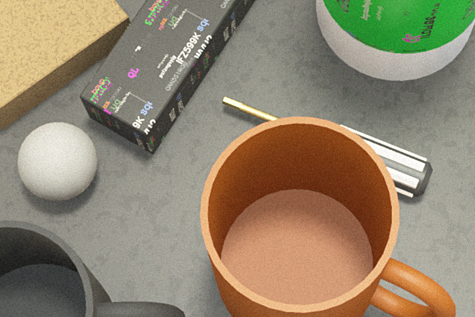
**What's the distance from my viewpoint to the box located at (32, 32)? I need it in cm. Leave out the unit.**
60.6

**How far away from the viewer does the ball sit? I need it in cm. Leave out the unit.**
56.8

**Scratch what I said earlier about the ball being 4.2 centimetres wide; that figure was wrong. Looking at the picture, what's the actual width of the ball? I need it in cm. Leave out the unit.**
3.9

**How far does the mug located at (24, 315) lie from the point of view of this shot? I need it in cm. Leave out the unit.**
57.4

